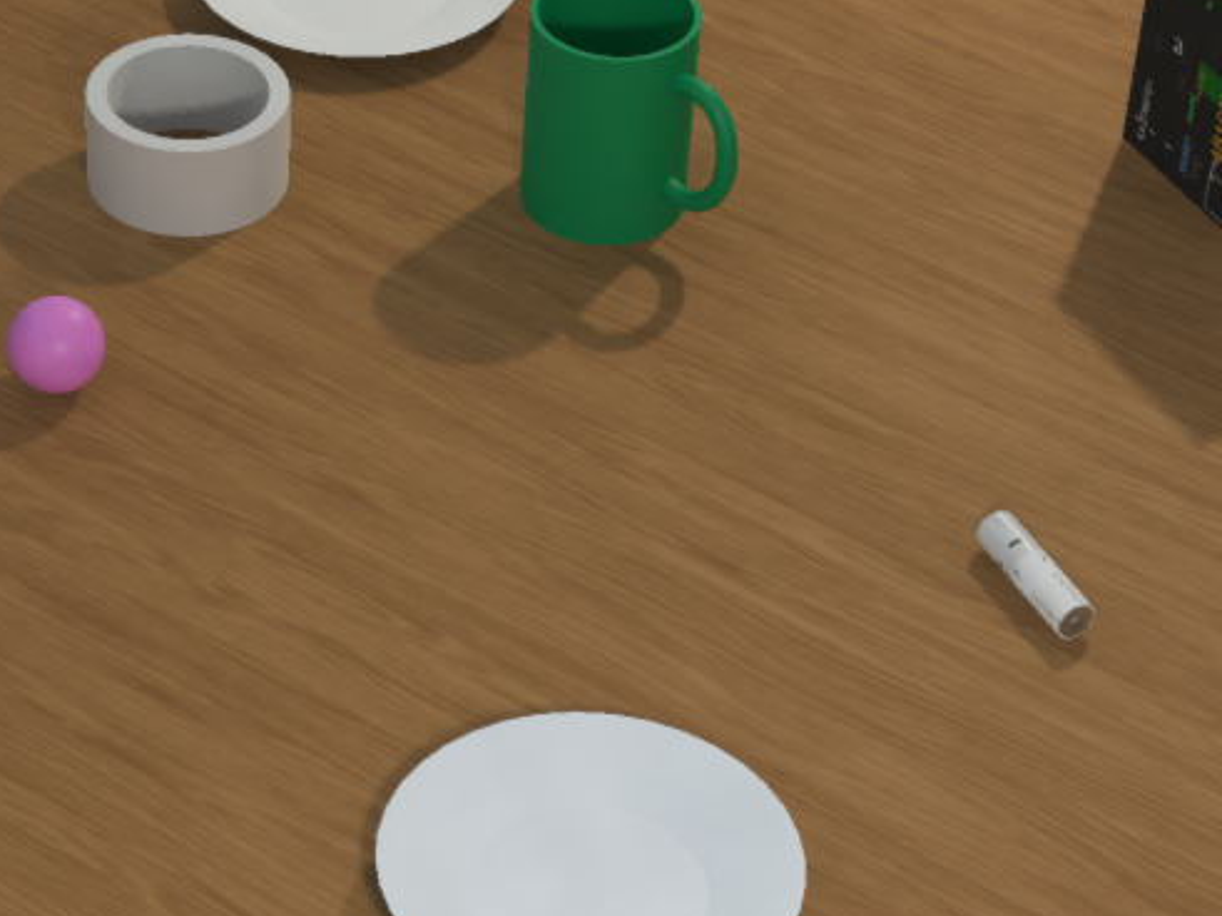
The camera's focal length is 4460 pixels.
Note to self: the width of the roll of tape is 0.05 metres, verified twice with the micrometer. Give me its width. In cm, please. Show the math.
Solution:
Physical size ~ 5.0 cm (your figure)
No estimate is needed, so the answer is 5.0 cm.
